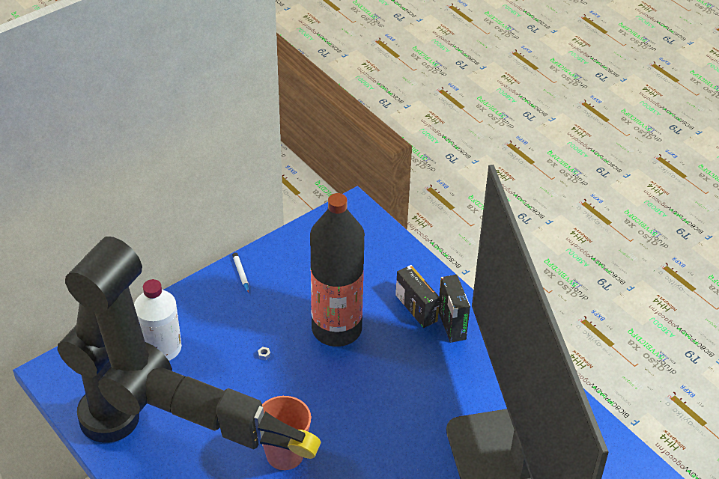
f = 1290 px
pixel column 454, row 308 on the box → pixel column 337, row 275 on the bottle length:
0.7ft
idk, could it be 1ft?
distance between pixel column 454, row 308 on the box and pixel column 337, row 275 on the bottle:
0.7ft
